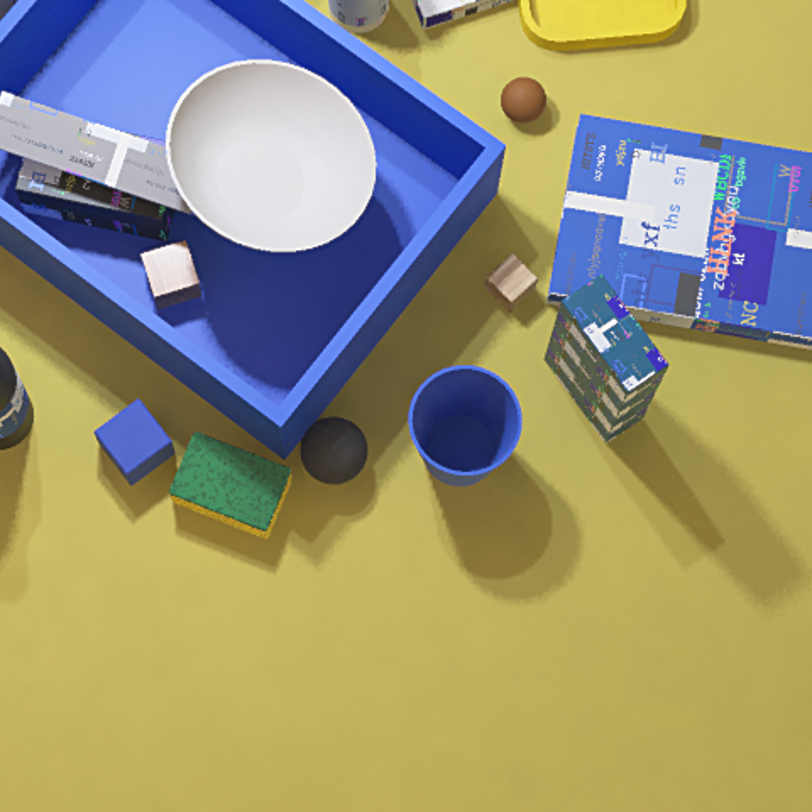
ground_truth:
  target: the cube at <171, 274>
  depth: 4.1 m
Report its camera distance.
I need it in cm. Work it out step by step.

Depth = 410.0 cm (from the question)
So the depth is 410.0 cm.
